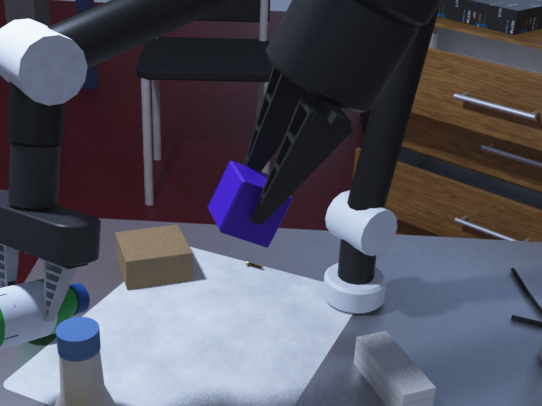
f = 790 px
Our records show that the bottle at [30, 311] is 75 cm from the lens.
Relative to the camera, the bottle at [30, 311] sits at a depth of 75 cm.
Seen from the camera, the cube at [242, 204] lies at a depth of 47.3 cm.
